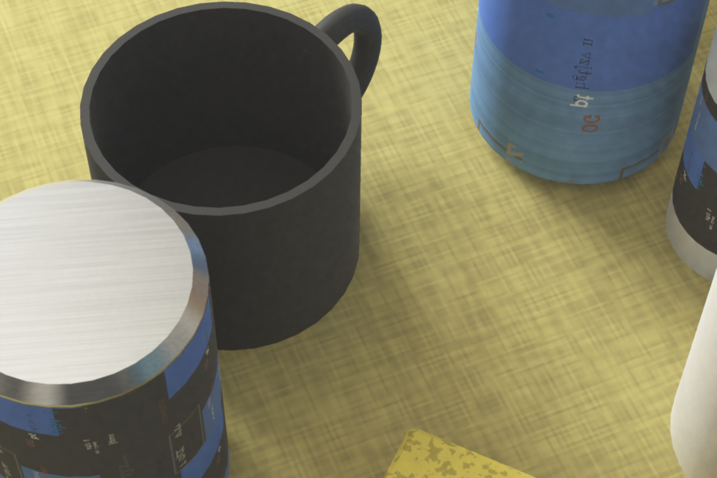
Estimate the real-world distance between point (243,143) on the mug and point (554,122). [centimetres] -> roughly 11.6 cm
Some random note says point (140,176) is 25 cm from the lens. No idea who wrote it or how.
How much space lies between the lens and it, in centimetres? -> roughly 59.1 cm
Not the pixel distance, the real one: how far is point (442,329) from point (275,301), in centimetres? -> roughly 6.2 cm
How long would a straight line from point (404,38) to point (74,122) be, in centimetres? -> roughly 13.2 cm
